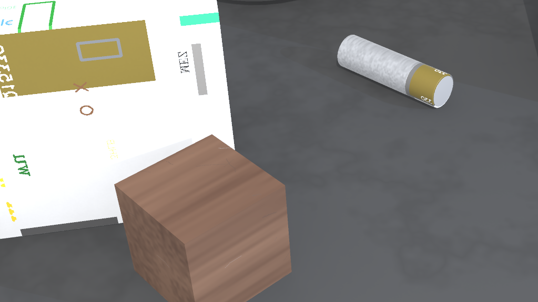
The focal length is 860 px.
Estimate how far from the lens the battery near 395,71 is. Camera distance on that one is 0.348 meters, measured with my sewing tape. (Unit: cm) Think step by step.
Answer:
Depth ~ 34.8 cm (your figure)
No estimate is needed, so the answer is 34.8 cm.
